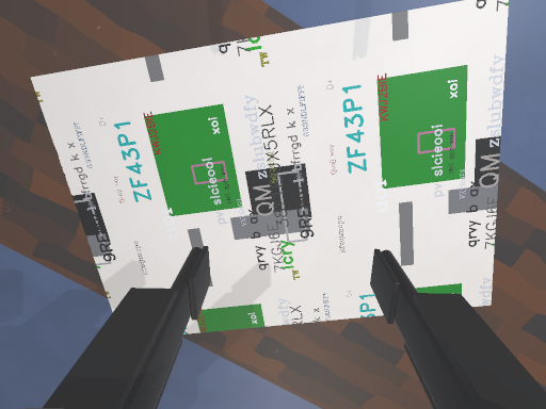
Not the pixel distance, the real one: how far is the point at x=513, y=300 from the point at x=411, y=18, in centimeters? Approximately 21.6 cm.
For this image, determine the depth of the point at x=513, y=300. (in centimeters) Approximately 24.7 cm.
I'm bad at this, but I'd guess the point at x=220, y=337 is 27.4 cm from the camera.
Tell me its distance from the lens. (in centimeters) Approximately 27 cm.
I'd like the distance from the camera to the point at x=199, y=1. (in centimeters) Approximately 19.5 cm.
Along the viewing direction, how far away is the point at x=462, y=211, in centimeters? Approximately 22.7 cm.
